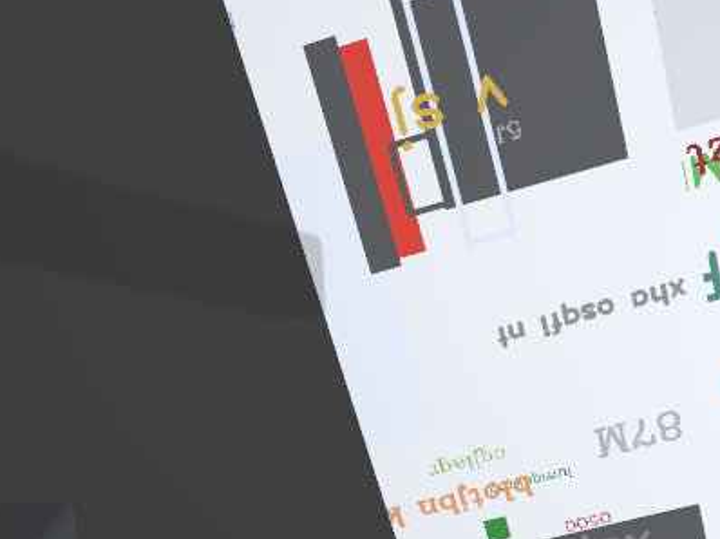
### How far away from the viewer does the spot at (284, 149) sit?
154 mm

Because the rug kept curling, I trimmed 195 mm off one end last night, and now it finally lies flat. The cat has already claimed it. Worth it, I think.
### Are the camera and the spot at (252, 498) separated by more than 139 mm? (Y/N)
Y

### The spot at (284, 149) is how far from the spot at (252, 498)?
78 mm

